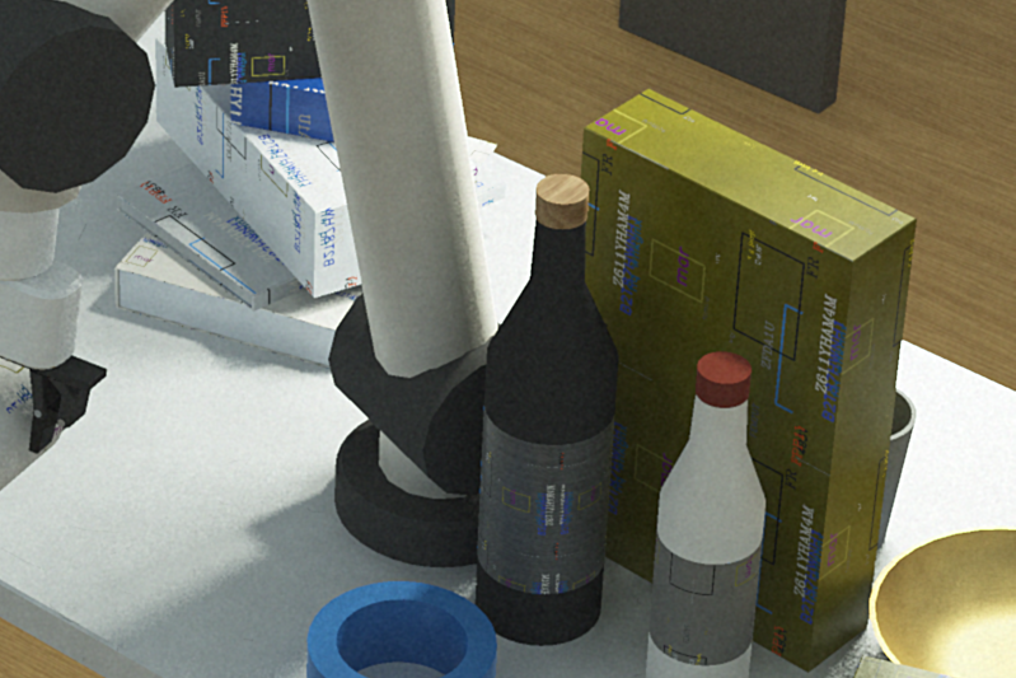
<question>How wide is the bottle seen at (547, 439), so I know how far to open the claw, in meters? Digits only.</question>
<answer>0.07</answer>
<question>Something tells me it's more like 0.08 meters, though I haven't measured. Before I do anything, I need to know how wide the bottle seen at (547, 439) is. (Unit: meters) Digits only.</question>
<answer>0.07</answer>
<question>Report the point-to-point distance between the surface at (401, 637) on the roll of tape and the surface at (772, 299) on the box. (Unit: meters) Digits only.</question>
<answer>0.31</answer>
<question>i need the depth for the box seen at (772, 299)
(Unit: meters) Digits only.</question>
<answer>2.26</answer>
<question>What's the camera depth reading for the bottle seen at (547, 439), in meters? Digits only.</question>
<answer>2.3</answer>
